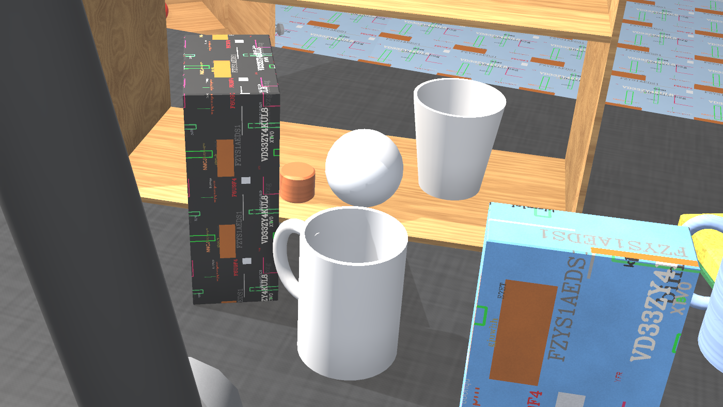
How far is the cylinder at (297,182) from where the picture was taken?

792 mm

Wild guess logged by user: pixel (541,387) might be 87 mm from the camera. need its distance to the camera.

496 mm

